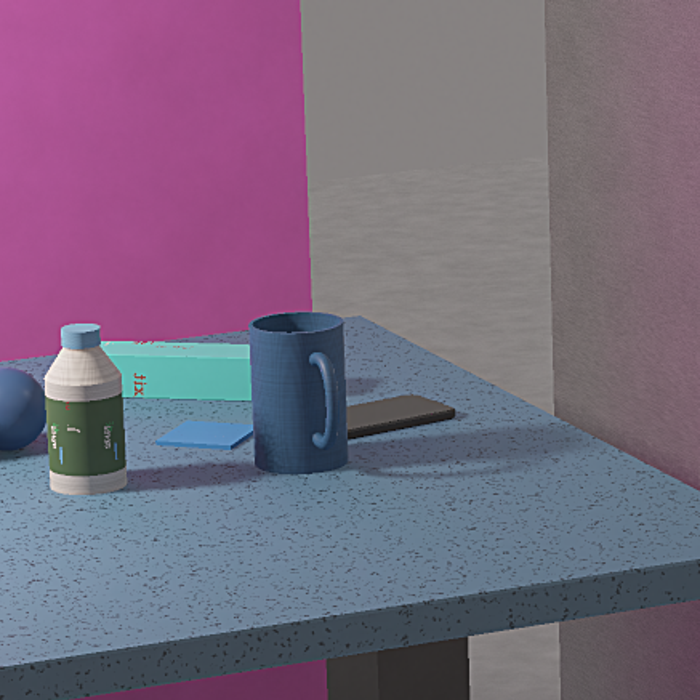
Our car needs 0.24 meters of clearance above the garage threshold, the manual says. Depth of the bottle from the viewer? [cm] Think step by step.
True size ≈ 13.0 cm
Endpoints: (80, 323), (89, 493)
Apparent size = √((89 - 80)² + (493 - 323)²) = 170 px
Focal length ≈ 3830 px
Distance = focal length × true size / apparent size = 3830 × 13.0 / 170 = 292.9 cm
